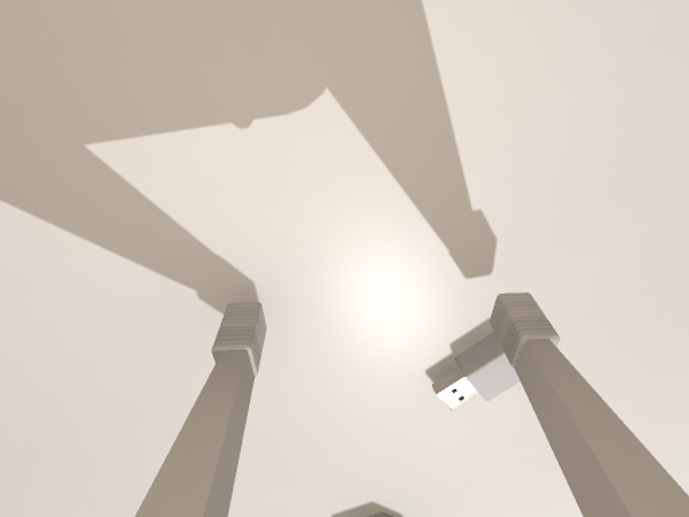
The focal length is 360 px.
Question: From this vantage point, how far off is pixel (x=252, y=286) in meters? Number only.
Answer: 0.102

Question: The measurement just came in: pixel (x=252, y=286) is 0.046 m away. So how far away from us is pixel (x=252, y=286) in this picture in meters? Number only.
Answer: 0.046

